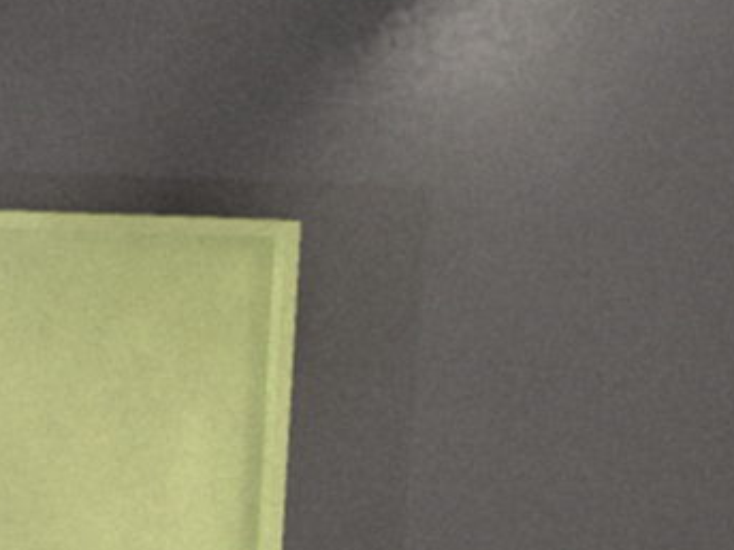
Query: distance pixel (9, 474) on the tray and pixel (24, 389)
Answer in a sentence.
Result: A string stretched from pixel (9, 474) on the tray to pixel (24, 389) would measure 24 millimeters.
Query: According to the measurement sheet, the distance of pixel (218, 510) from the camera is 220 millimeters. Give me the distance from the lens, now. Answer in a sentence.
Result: The depth of pixel (218, 510) is 220 millimeters.
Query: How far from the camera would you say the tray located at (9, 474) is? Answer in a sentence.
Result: The z-distance from the camera to the tray located at (9, 474) is 206 millimeters.
